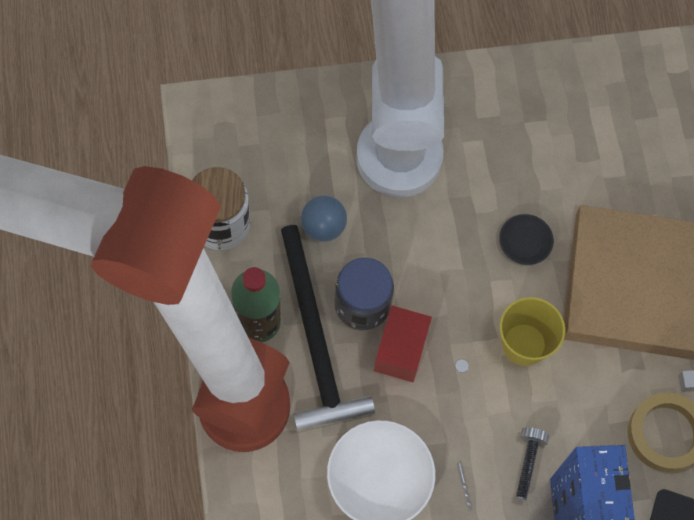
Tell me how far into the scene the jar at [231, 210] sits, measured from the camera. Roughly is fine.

2 m

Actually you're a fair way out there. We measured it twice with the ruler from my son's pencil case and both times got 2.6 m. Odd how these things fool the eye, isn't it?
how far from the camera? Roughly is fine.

2.6 m

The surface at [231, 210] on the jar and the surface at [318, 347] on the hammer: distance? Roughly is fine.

0.3 m

